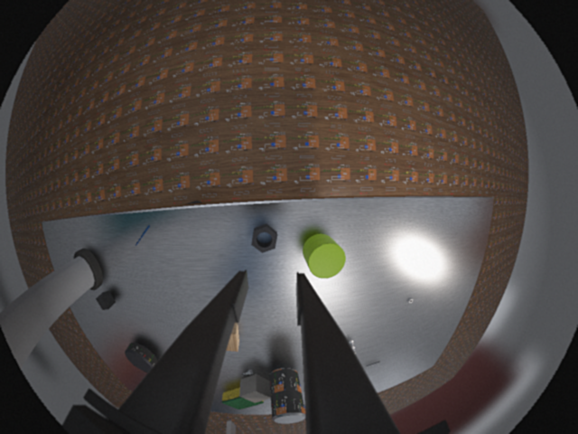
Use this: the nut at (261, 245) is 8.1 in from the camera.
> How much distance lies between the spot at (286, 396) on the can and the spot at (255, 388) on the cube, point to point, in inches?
2.5 in
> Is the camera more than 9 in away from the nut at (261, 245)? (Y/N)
N
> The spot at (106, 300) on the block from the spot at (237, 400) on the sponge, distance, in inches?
I get 12.1 in.
